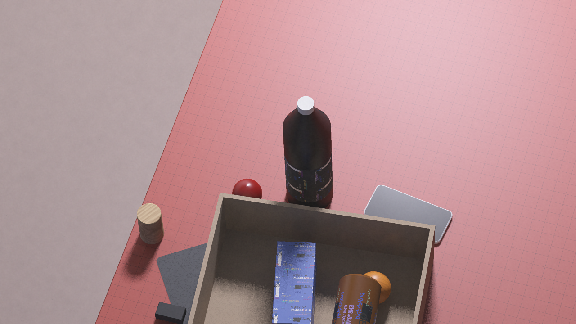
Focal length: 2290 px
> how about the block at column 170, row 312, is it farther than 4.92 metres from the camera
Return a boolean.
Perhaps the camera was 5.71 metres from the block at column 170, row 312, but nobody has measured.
false
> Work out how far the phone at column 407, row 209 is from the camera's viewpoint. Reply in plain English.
4.29 metres, roughly.
